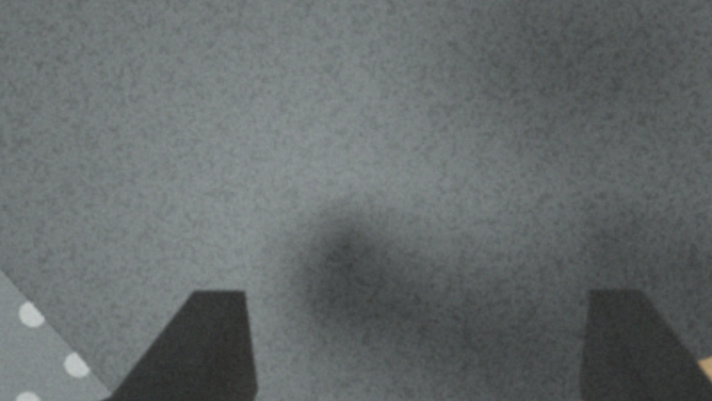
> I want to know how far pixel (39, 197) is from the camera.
Around 0.17 m
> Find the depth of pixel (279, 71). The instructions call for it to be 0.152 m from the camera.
Around 0.161 m
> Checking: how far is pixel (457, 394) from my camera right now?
Around 0.164 m
